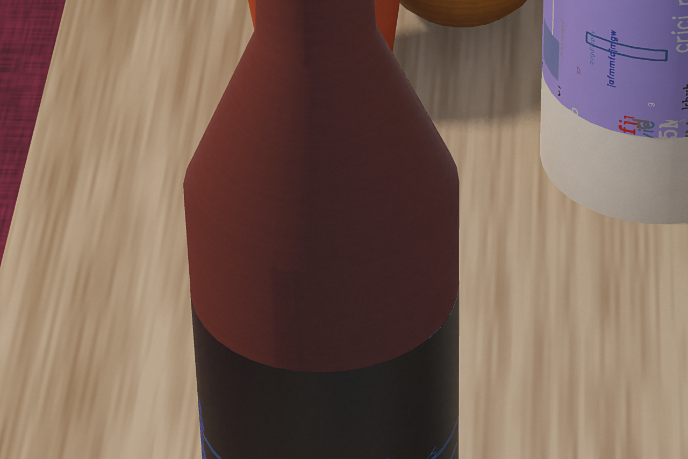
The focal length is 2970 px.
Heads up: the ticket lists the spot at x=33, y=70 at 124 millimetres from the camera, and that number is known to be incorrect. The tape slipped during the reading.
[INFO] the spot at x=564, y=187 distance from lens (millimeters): 1108
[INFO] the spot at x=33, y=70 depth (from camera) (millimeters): 2239
